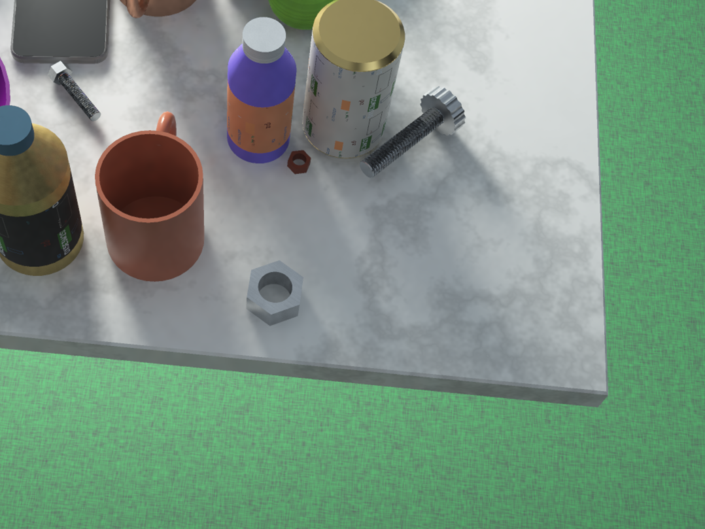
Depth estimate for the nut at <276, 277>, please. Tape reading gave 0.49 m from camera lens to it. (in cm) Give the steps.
Distance from the camera ≈ 49.0 cm (given)
No estimate is needed, so the answer is 49.0 cm.
